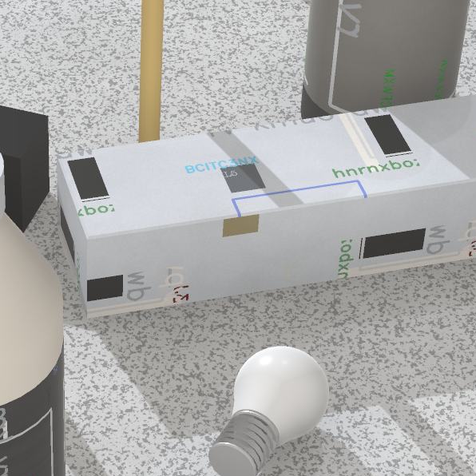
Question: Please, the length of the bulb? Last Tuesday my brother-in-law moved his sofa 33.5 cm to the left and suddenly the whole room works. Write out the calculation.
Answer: Depth ≈ 58.9 cm
Edges: (208, 455), (317, 362)
Size in pixels = √((317 − 208)² + (455 − 362)²) = 143 px
Focal length ≈ 1880 px
Real size = depth × size in pixels / focal length = 58.9 × 143 / 1880 = 4.5 cm
